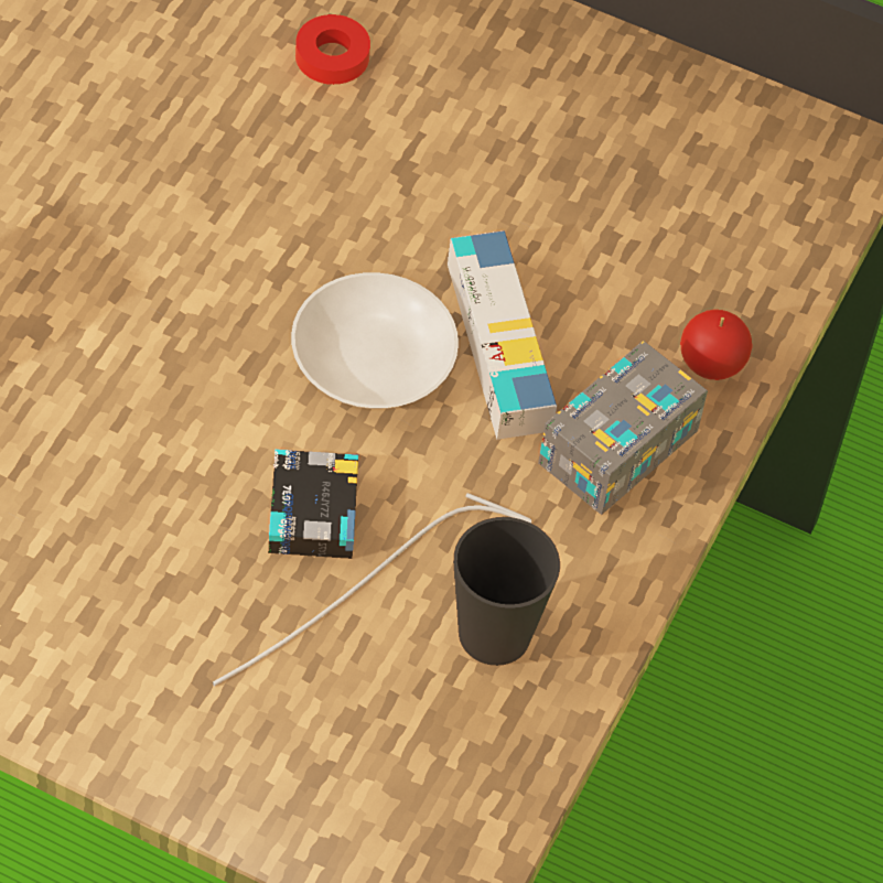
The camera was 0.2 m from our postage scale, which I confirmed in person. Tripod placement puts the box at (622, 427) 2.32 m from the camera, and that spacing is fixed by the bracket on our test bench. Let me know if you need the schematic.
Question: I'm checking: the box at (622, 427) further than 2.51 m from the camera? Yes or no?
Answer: No.

